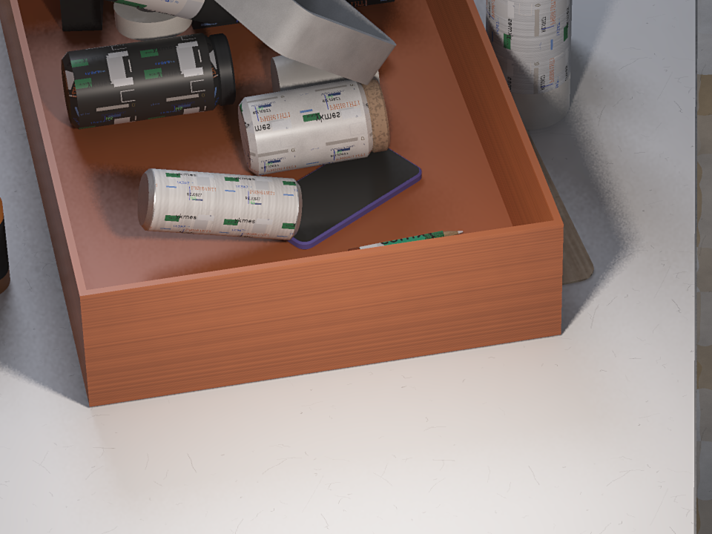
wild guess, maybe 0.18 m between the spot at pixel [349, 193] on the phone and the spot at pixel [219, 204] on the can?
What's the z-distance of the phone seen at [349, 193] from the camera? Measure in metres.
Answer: 3.21 m
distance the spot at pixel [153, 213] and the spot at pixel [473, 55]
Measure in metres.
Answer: 0.34 m
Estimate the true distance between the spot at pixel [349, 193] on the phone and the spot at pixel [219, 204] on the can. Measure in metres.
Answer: 0.15 m
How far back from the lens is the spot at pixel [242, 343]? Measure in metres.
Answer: 3.01 m
